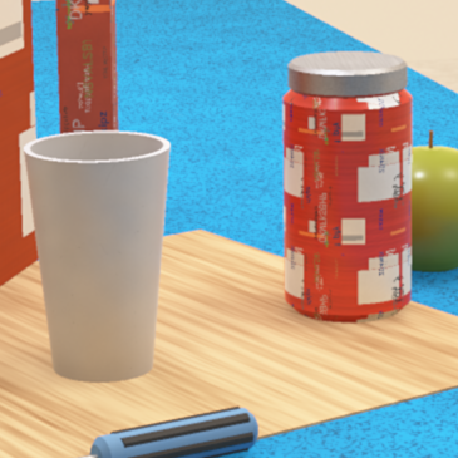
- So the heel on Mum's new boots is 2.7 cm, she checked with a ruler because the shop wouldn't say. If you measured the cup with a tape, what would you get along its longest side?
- About 12.9 cm
